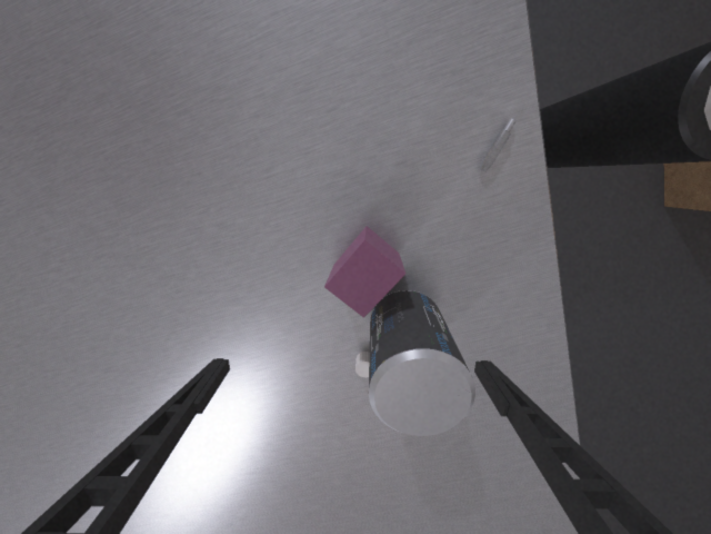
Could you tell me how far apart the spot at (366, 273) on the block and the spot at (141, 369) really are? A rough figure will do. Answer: About 31 centimeters.
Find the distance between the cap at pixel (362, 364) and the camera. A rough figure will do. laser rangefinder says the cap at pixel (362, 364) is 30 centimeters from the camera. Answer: 30 centimeters.
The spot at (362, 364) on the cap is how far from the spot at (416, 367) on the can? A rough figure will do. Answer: About 12 centimeters.
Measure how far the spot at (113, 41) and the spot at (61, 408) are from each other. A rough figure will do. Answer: About 43 centimeters.
